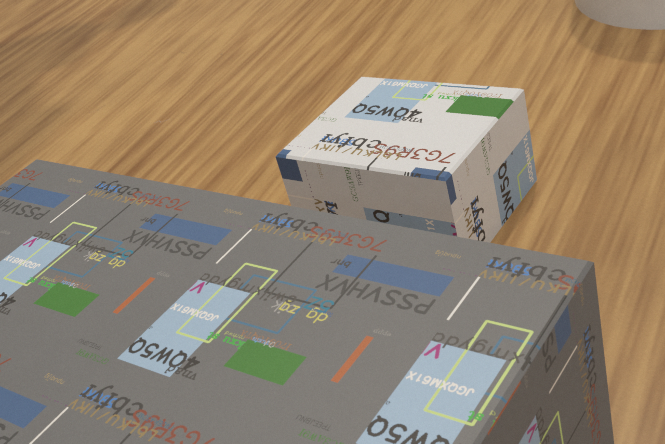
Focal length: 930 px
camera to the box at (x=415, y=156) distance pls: 10.8 inches
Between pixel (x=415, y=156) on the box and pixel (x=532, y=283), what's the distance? 4.1 inches
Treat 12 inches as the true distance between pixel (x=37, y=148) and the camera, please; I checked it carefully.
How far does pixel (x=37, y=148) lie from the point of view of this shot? 12 inches
